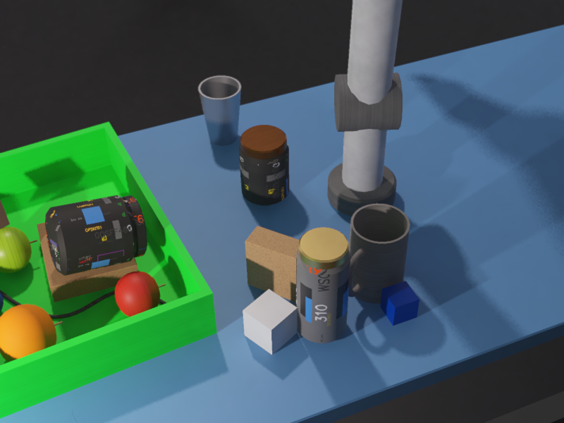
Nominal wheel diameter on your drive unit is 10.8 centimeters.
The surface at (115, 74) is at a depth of 293.1 centimeters.
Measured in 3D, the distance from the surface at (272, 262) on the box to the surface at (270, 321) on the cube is 8.9 centimeters.
